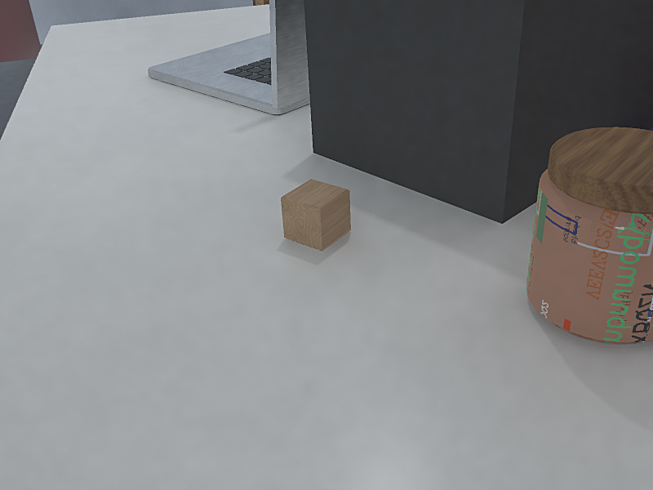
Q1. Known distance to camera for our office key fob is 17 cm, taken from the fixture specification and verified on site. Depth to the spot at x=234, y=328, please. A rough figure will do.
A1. 39 cm

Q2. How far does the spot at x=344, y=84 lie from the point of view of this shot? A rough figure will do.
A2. 55 cm

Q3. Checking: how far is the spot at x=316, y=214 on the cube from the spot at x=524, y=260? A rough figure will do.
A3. 14 cm

